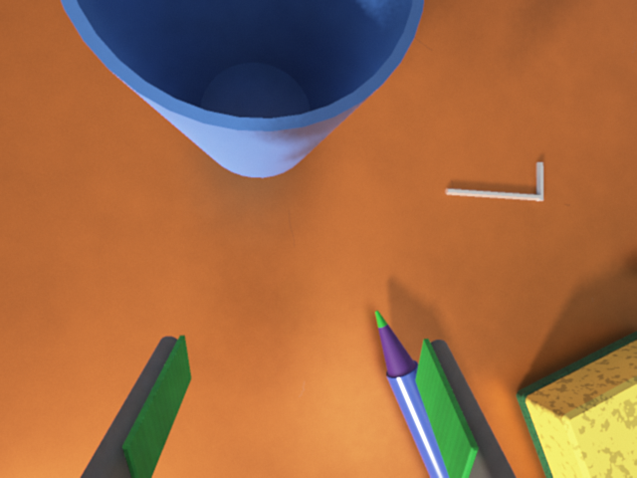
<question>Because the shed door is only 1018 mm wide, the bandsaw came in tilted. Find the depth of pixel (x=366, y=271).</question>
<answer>approx. 182 mm</answer>
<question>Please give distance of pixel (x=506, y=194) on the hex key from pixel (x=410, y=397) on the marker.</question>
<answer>approx. 120 mm</answer>
